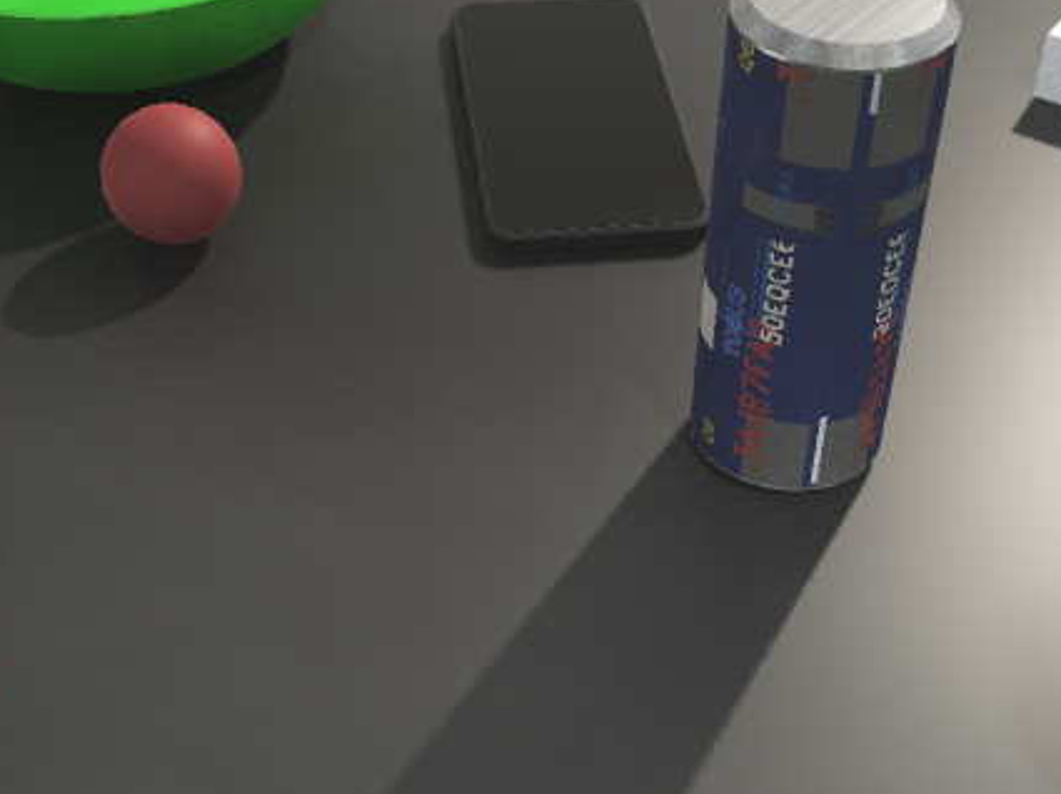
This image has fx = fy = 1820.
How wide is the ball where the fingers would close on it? 4.1 centimeters
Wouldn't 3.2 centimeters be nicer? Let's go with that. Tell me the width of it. 4.1 centimeters
